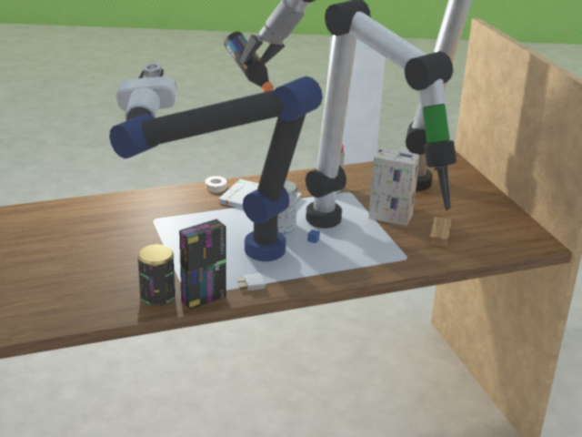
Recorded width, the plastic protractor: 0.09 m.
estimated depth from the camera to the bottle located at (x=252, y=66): 2.27 m
